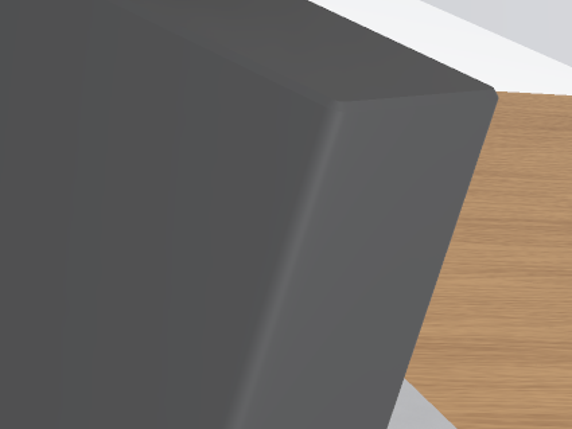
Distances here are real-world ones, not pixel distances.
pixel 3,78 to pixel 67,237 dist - 2.4 centimeters
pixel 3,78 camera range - 47.9 centimeters
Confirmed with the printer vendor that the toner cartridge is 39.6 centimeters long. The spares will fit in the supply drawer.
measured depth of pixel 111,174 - 47 centimeters
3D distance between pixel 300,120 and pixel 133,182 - 2.8 centimeters
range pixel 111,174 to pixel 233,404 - 3.5 centimeters
